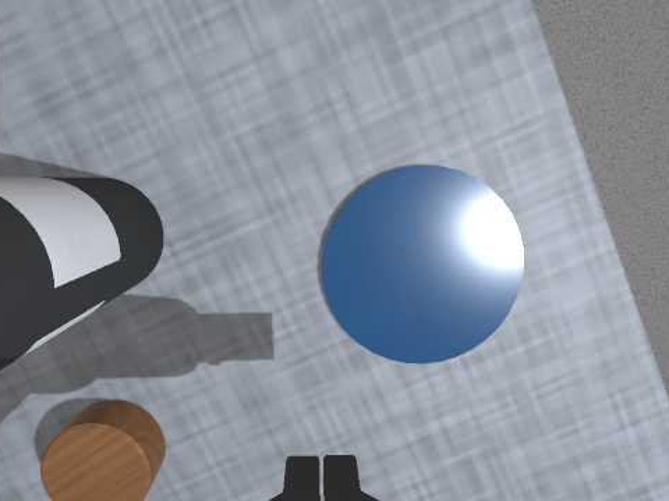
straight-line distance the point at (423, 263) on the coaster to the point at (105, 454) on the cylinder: 6.7 in
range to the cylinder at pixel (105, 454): 8.1 in
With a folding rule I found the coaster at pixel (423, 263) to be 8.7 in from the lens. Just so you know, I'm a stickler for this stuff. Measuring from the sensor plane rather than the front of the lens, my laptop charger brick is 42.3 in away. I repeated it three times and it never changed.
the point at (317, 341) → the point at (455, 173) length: 4.1 in
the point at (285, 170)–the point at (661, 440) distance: 9.3 in
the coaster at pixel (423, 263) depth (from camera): 8.7 in
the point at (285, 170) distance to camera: 8.5 in
